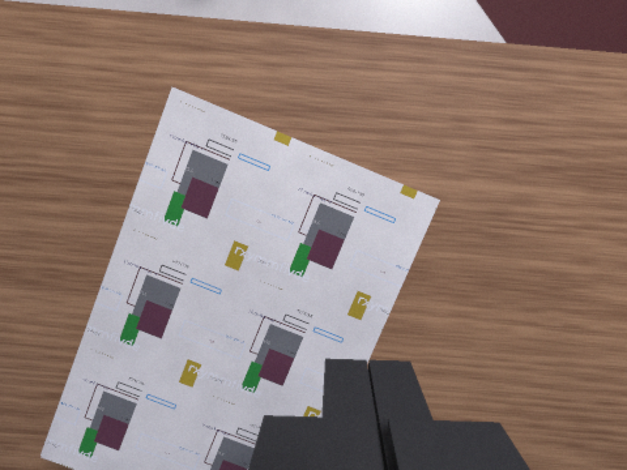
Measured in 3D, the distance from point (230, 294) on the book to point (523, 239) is 180 millimetres.
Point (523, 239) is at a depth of 239 millimetres.
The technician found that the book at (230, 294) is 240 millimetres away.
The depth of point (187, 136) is 230 millimetres.
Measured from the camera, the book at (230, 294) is 240 millimetres away.
